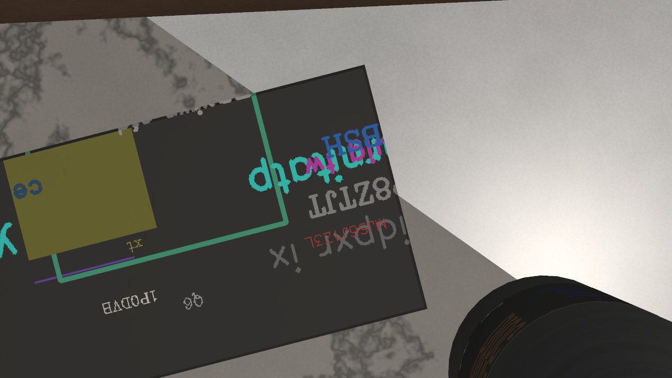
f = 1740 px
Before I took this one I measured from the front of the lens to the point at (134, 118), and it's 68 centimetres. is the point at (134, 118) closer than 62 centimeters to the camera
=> No
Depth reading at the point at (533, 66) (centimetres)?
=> 67.6 centimeters
